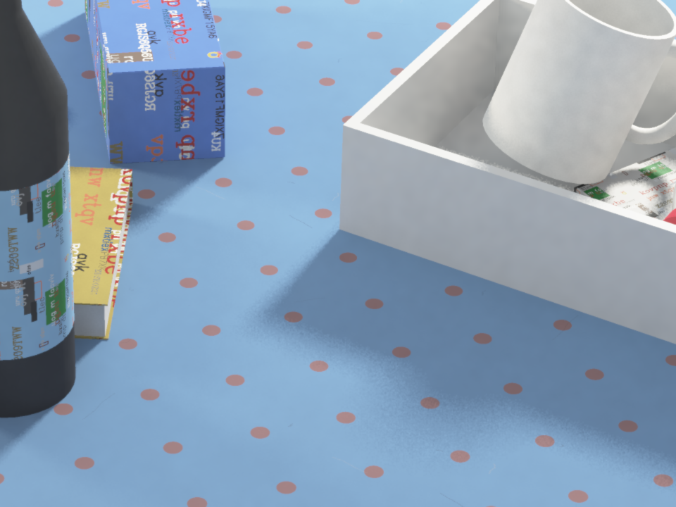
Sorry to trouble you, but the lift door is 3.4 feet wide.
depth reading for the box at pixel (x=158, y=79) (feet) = 5.8
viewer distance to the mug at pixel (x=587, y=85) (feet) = 5.5
